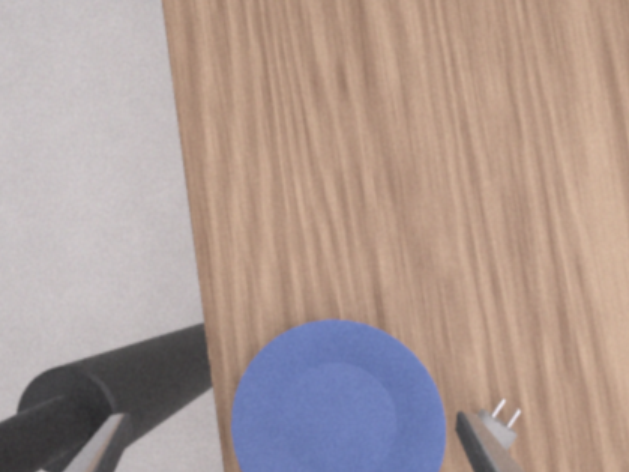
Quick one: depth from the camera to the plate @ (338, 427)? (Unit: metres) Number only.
0.417
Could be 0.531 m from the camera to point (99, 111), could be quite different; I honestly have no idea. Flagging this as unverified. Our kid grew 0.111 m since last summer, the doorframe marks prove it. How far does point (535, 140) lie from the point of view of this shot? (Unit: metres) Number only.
0.416
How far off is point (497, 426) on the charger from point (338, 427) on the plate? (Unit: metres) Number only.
0.117
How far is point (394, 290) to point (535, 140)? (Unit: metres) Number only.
0.156
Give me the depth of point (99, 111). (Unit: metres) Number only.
1.23
